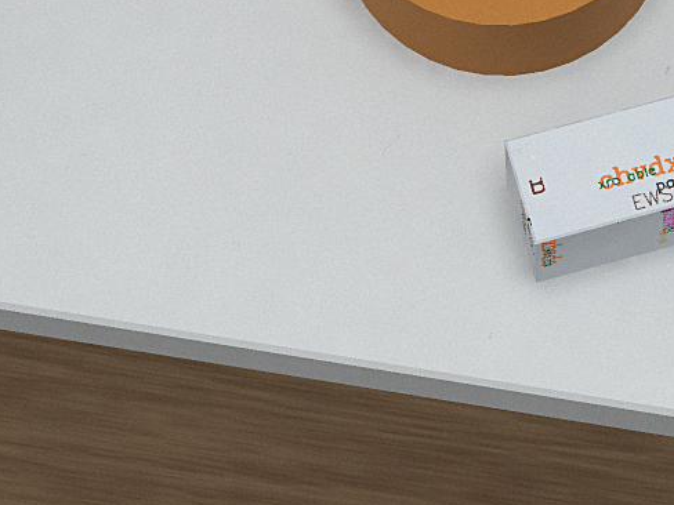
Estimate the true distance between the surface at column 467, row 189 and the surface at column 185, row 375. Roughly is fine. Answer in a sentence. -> Measured in 3D, the distance from the surface at column 467, row 189 to the surface at column 185, row 375 is 0.7 m.
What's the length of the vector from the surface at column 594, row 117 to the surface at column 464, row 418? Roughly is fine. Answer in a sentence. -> The surface at column 594, row 117 and the surface at column 464, row 418 are 0.8 m apart.
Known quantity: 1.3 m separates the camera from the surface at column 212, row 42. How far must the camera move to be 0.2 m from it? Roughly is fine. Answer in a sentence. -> That would be 1.1 m.
